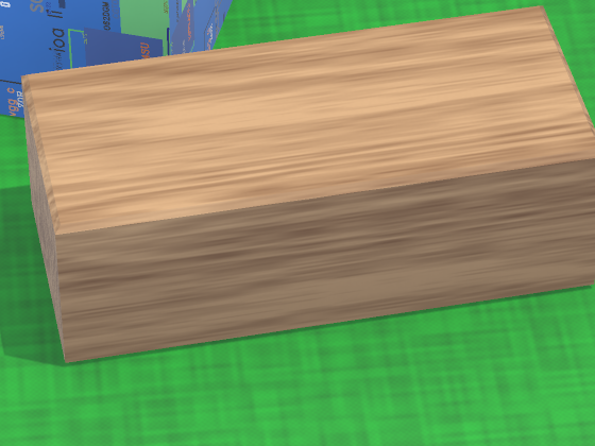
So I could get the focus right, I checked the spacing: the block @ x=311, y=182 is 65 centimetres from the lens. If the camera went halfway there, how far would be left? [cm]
32.5
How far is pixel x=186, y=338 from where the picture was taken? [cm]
67
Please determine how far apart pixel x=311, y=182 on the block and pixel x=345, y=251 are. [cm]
2
